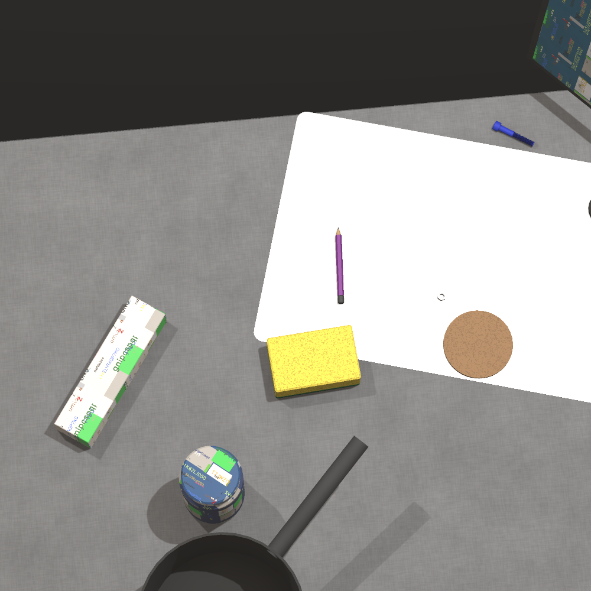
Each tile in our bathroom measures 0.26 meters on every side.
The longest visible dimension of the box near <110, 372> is 0.19 meters.
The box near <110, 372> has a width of 0.05 meters.
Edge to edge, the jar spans 0.08 meters.
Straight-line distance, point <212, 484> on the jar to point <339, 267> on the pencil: 0.36 meters.
